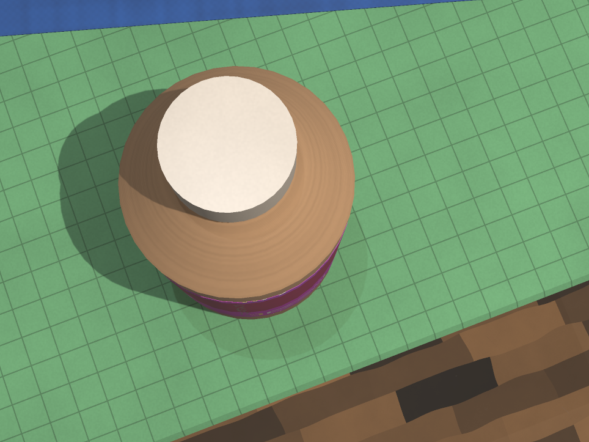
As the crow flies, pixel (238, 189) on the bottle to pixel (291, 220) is 2.5 centimeters.
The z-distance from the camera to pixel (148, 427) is 32.1 centimeters.
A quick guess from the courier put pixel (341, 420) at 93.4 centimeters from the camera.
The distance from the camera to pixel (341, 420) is 99.2 centimeters.
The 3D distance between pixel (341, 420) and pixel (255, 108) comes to 81.8 centimeters.
